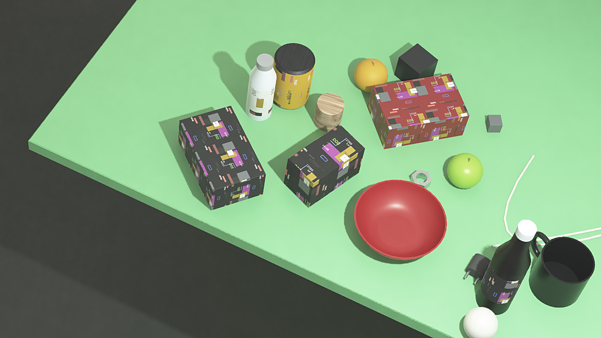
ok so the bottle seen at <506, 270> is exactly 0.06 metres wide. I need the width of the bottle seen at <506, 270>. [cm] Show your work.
Physical size ≈ 6.0 cm (your figure)
No estimate is needed, so the answer is 6.0 cm.
